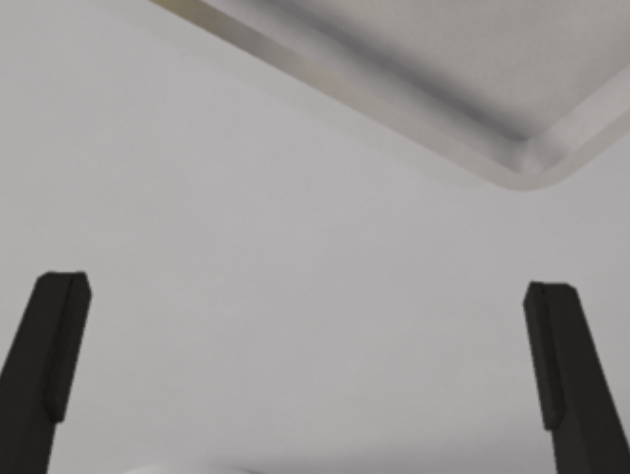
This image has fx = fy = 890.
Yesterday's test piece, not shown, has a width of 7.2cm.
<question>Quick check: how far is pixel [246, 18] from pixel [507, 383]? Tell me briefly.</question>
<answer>Somewhere around 24.2cm.</answer>
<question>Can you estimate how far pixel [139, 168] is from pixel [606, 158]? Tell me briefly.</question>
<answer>Roughly 15.4cm in a straight line.</answer>
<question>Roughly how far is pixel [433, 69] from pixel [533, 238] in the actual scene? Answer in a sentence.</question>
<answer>It's about 9.6cm.</answer>
